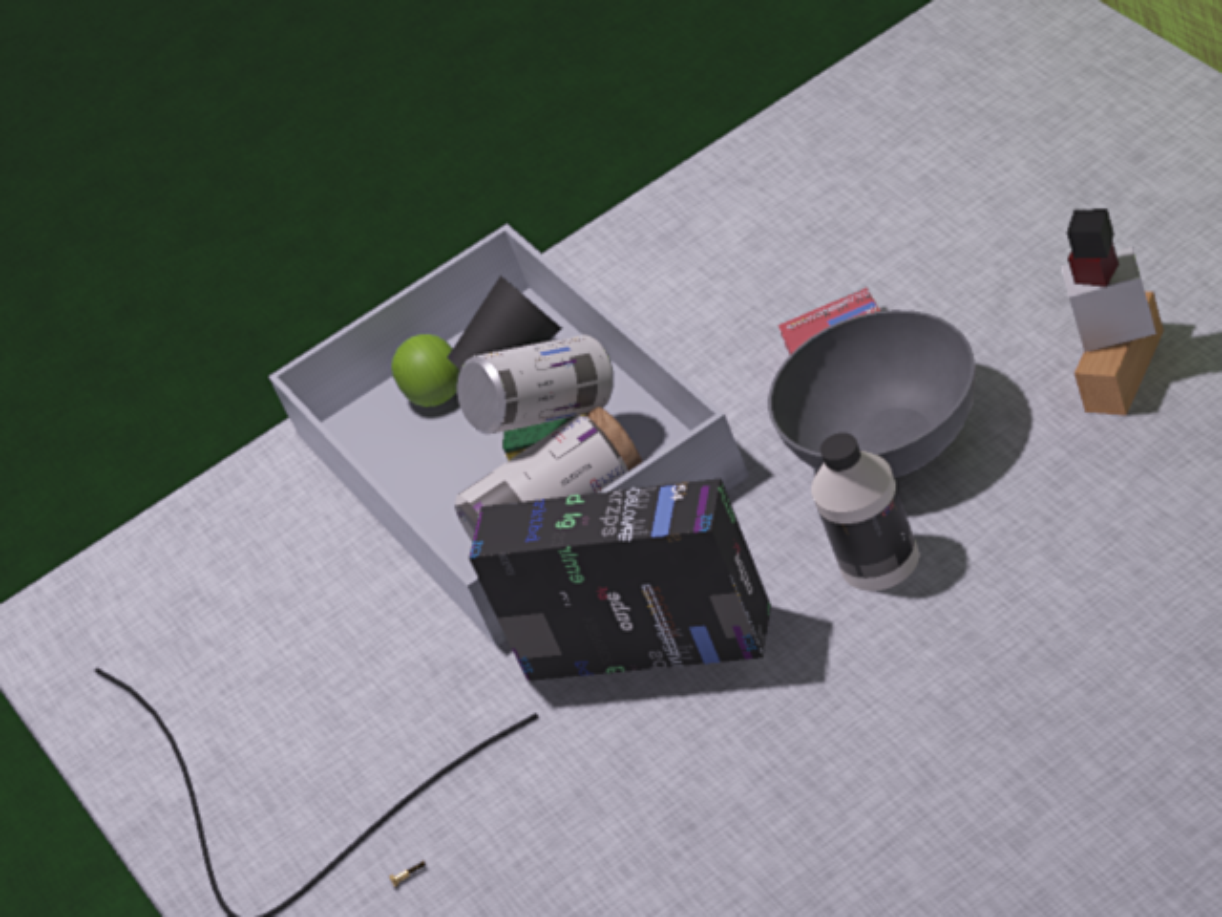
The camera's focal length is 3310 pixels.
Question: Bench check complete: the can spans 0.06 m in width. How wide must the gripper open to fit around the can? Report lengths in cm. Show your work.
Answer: Actual size = 6.0 cm (your figure)
Answer: 6.0 cm
